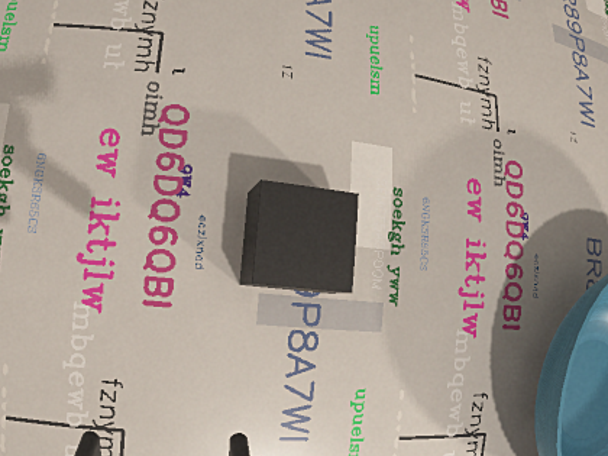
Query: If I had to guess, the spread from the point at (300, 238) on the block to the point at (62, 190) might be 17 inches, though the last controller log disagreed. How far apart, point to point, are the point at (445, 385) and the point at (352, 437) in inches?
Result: 2.5
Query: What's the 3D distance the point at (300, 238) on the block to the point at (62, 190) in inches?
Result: 4.8
